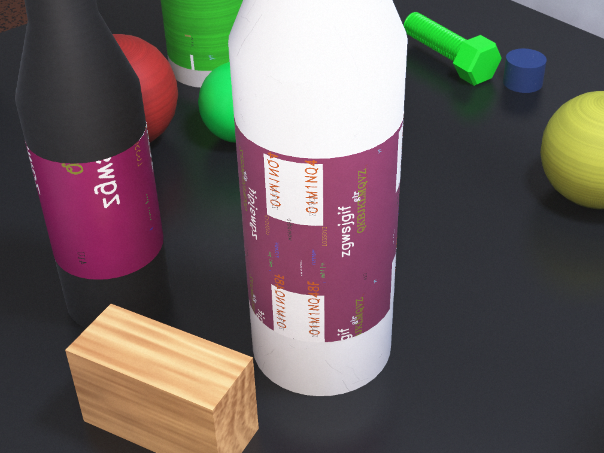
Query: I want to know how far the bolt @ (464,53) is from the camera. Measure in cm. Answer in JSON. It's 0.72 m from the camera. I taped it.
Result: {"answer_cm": 72}
